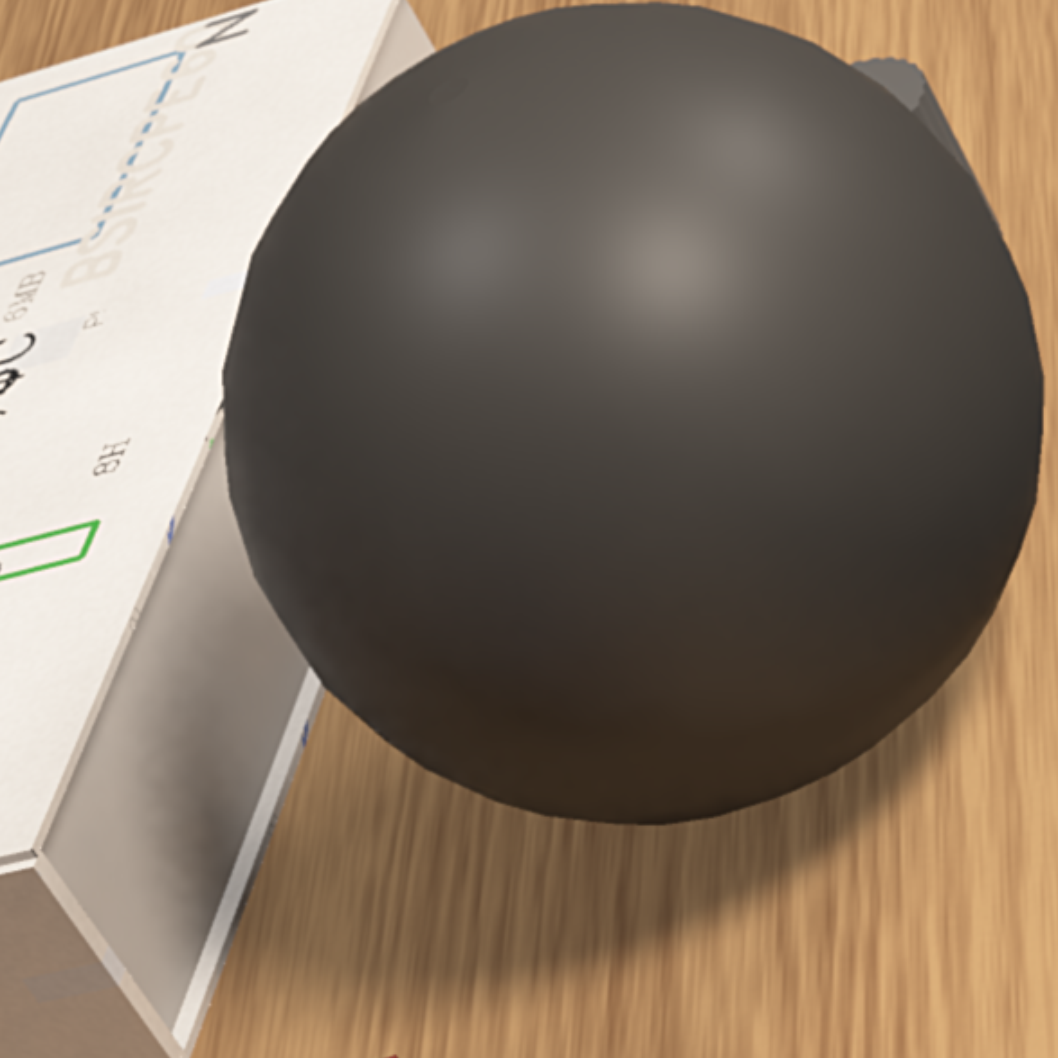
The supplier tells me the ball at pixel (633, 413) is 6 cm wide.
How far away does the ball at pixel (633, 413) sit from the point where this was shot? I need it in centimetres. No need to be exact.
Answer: About 32 cm.
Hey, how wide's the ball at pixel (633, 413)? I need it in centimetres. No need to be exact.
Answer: 6 cm.
